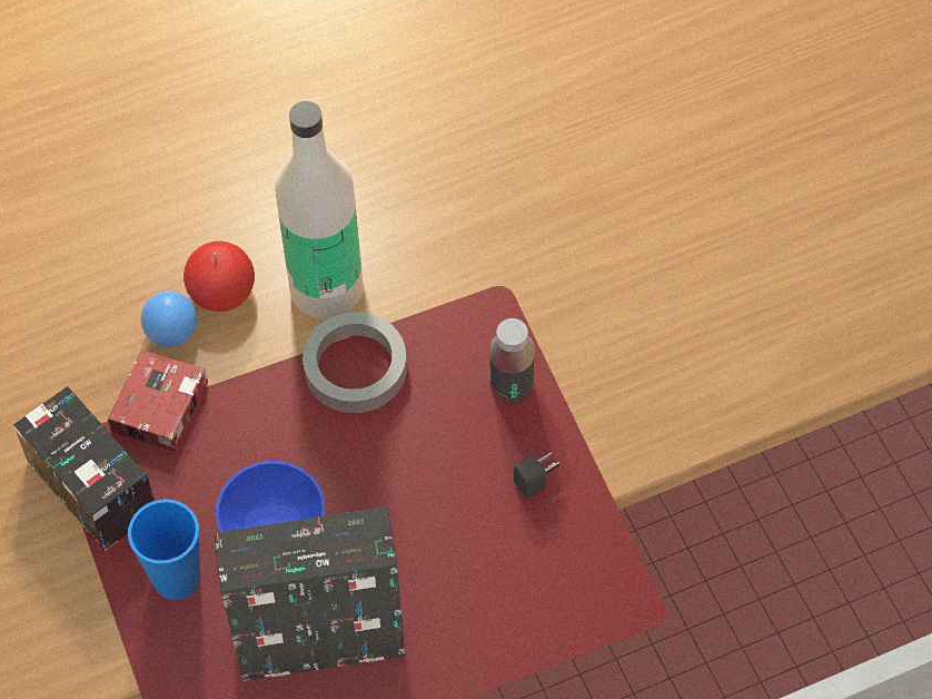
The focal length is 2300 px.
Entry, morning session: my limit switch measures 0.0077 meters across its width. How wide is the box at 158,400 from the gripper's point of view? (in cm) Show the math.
Distance from the camera ≈ 228.3 cm
Opposite edges: (125, 384), (191, 415)
Span in the image = √((191 - 125)² + (415 - 384)²) = 73 px
Physical span = distance from the camera · span in the image / focal length = 228.3 · 73 / 2300 = 7.2 cm
